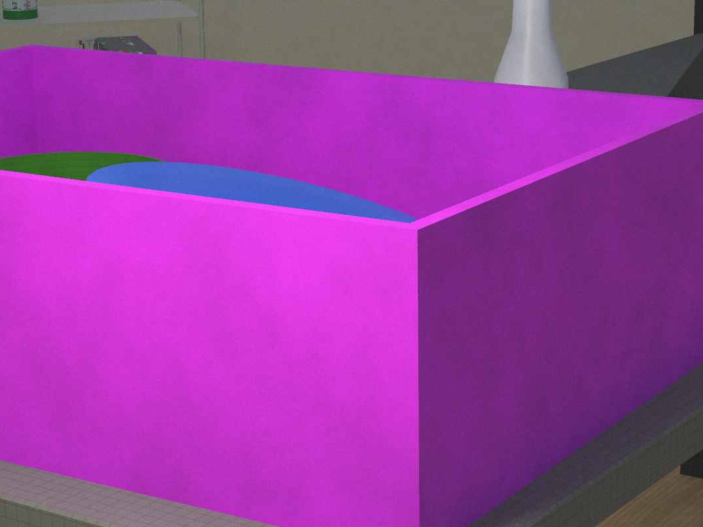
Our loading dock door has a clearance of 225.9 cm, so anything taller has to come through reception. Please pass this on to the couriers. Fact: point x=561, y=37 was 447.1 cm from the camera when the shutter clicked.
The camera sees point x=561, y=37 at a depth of 447.1 cm.
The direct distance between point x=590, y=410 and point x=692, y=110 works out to 25.7 cm.
